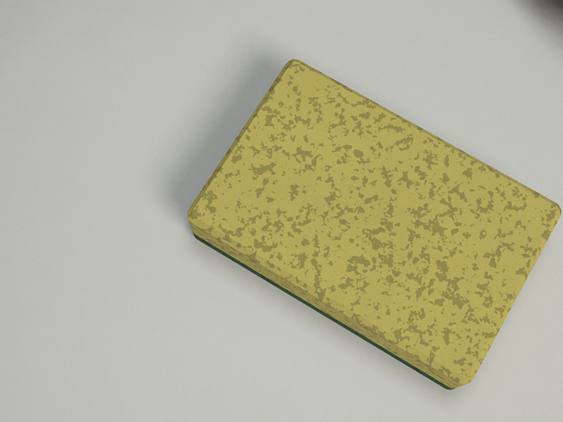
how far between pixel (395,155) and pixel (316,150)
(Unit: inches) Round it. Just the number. 1
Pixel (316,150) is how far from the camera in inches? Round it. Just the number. 12
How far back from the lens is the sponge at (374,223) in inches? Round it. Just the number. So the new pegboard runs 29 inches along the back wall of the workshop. 12
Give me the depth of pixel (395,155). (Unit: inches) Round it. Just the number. 12
